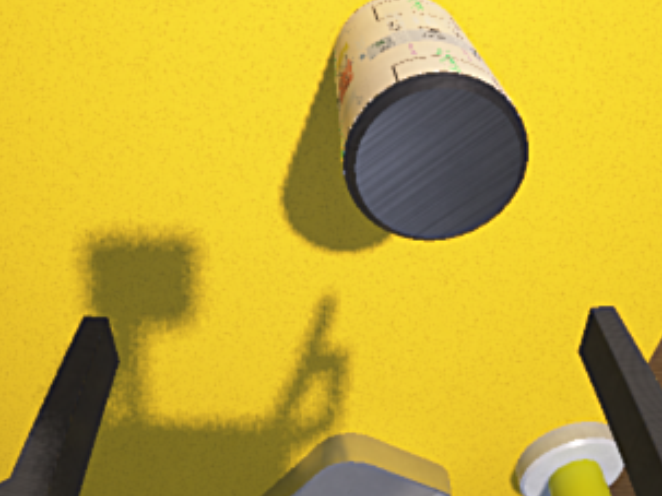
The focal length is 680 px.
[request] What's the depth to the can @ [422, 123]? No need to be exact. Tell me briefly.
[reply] Close to 22 cm.
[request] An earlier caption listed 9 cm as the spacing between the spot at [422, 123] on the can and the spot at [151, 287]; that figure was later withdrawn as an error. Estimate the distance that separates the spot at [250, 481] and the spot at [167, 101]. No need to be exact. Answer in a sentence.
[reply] I'd say 32 cm.
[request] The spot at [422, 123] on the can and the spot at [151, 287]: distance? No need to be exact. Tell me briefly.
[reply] roughly 24 cm
